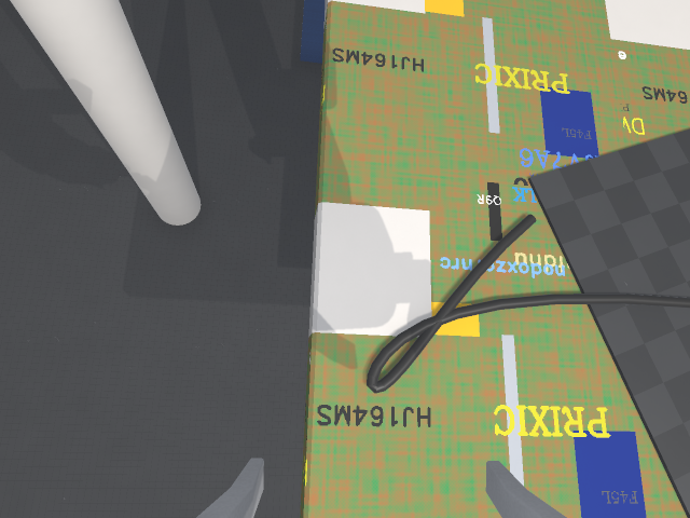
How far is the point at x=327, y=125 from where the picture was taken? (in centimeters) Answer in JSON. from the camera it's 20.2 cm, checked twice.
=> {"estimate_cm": 20.2}
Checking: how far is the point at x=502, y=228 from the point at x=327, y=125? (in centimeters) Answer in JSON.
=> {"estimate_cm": 8.8}
